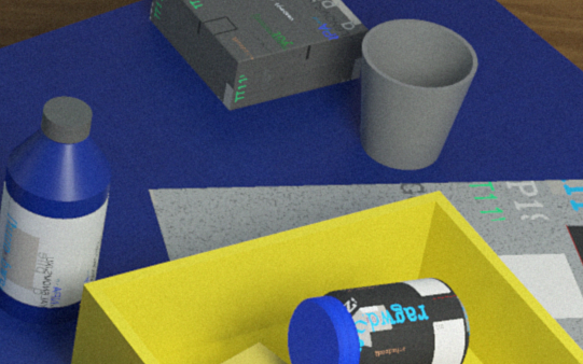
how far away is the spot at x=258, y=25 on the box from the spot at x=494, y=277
approximately 0.31m
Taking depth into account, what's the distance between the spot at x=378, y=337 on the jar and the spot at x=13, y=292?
approximately 0.26m
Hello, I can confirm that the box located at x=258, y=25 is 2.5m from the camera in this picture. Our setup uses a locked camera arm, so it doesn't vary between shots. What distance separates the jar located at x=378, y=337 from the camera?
approximately 2.16m
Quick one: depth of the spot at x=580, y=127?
approximately 2.54m
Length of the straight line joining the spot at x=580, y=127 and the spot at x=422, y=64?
approximately 0.13m
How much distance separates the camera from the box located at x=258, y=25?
2.5m
